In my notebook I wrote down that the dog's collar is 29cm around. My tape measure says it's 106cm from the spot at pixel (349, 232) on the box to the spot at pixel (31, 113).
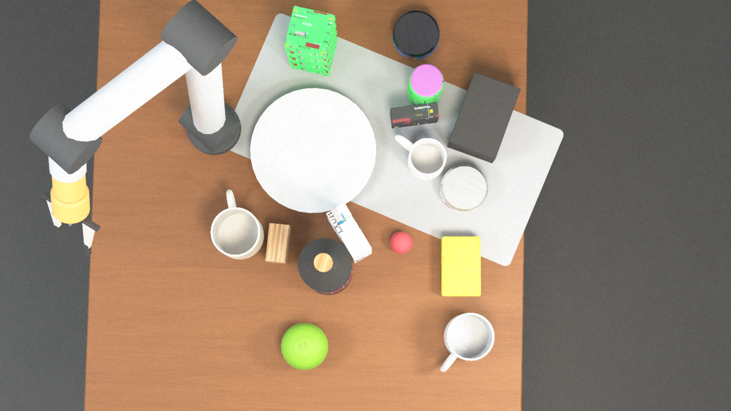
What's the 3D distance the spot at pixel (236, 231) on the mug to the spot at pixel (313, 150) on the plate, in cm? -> 16cm
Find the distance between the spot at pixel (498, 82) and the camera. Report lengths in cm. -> 214cm
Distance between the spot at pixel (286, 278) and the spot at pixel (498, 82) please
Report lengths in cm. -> 40cm
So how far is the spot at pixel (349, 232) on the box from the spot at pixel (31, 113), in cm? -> 106cm
